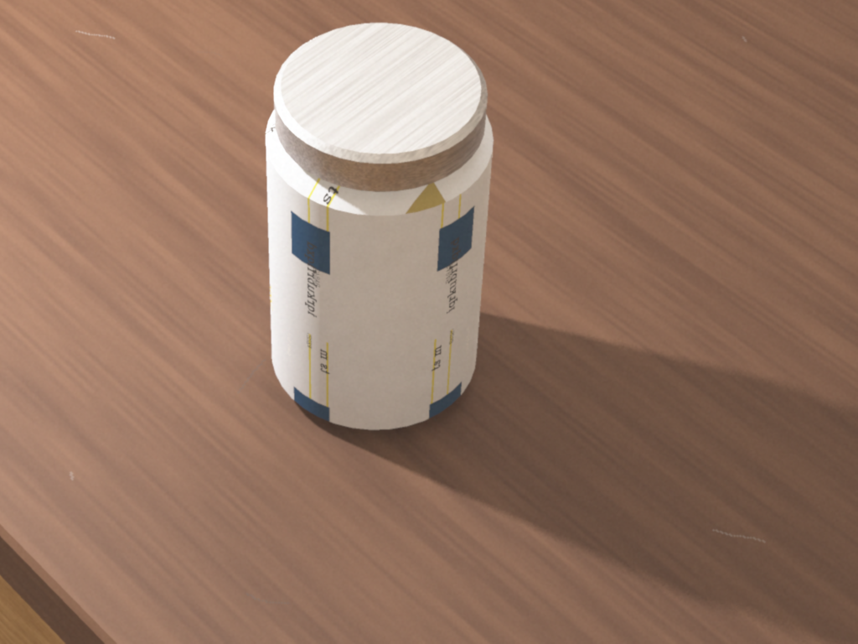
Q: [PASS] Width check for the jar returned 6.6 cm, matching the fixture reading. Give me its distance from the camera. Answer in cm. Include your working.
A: True span ≈ 6.6 cm, as given
Endpoints: (268, 229), (486, 223)
Apparent span = √((486 − 268)² + (229 − 223)²) = 218 px
Focal length ≈ 2060 px
Depth = focal length × true span ÷ apparent span = 2060 × 6.6 ÷ 218 = 62.4 cm
